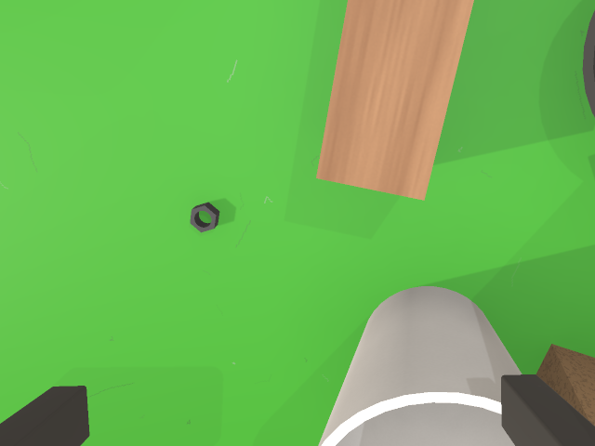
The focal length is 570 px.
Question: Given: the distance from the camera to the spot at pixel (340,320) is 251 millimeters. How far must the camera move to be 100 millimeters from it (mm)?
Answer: 151 millimeters

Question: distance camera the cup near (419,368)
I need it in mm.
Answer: 165 millimeters

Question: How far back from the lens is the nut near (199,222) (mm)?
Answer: 244 millimeters

